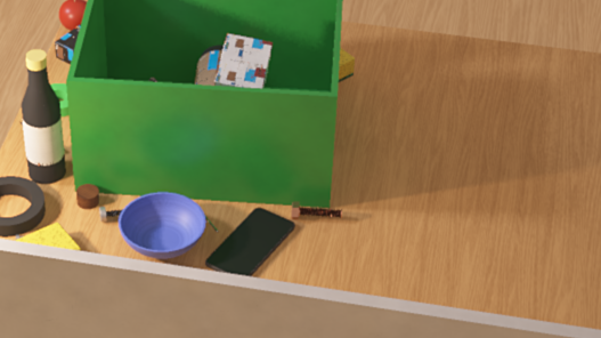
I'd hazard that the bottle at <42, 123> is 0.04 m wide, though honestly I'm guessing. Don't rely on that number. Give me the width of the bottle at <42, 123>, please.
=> About 0.06 m
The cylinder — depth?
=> About 2.39 m
